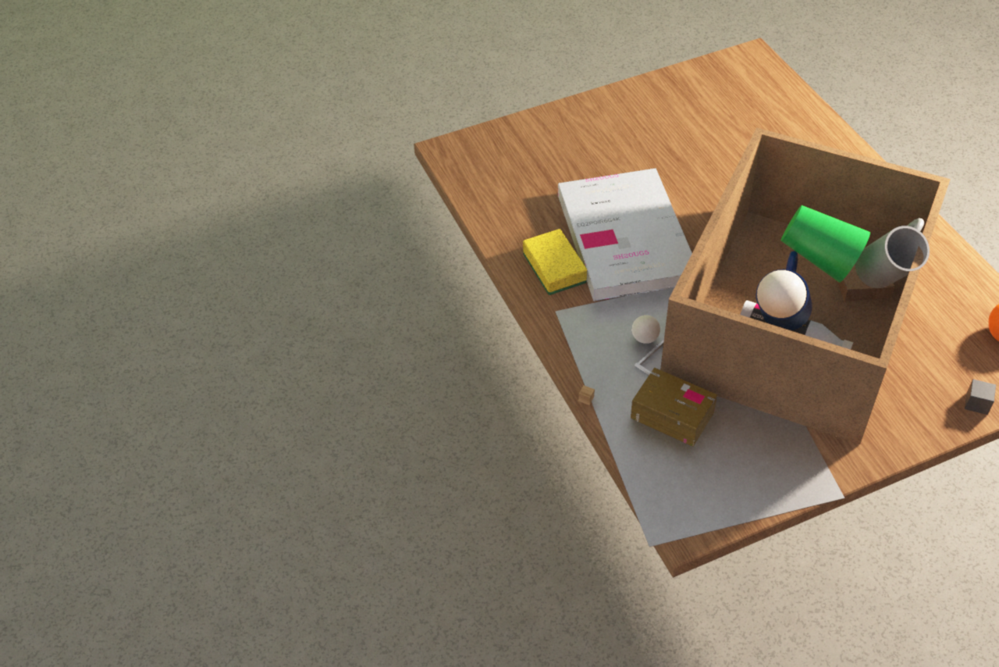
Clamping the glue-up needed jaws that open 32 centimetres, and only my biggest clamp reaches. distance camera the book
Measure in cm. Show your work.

Actual size ≈ 17.9 cm
Opposite edges: (576, 249), (675, 216)
Apparent size = √((675 − 576)² + (249 − 216)²) = 104 px
Focal length ≈ 1180 px
Depth = focal length × actual size / apparent size = 1180 × 17.9 / 104 = 203.1 cm
